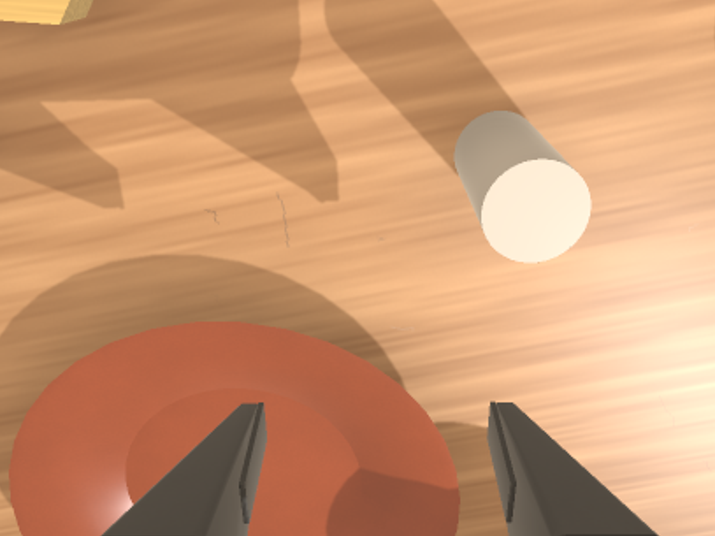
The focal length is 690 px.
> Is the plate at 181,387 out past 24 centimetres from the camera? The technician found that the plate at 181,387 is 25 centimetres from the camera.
yes
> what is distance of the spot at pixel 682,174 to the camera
It's 23 centimetres away.
